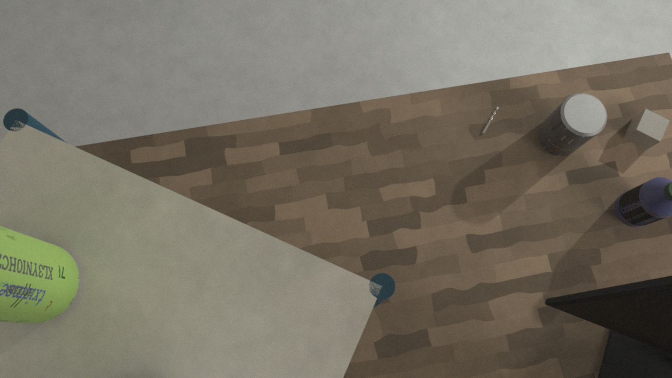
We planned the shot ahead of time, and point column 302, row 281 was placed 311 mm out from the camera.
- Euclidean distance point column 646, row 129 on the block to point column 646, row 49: 916 mm
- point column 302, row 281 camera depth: 311 mm
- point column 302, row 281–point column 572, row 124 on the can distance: 528 mm
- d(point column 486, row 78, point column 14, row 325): 1378 mm
